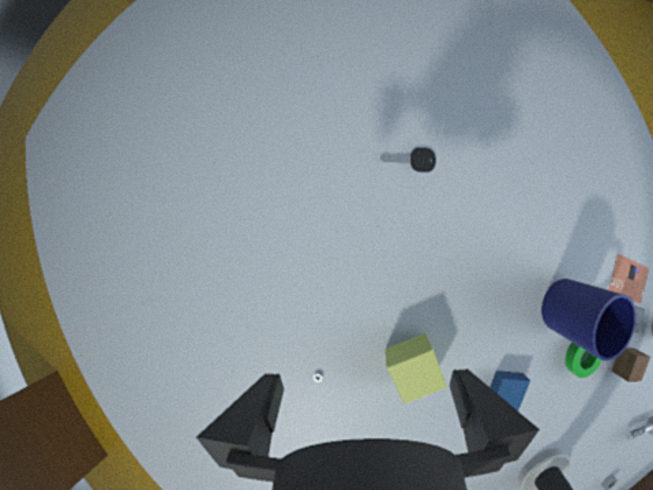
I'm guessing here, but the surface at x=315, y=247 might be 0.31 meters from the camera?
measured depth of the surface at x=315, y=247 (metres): 0.302
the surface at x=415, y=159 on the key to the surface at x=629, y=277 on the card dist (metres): 0.335
